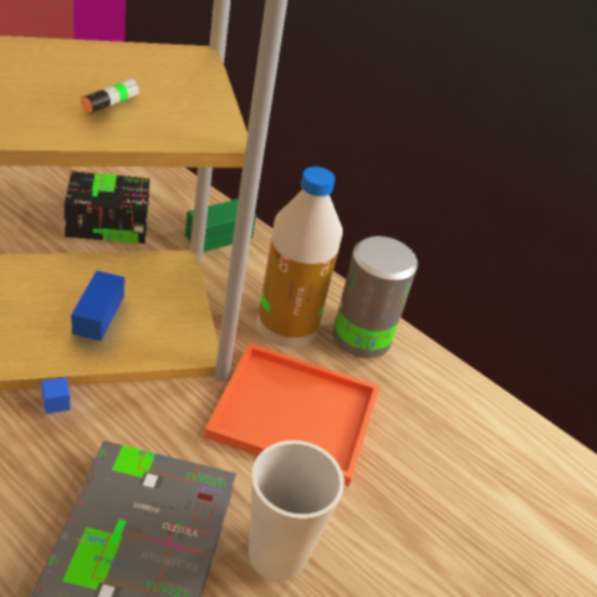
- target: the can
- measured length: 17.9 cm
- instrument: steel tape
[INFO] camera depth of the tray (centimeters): 112.2
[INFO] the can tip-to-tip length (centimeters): 17.9
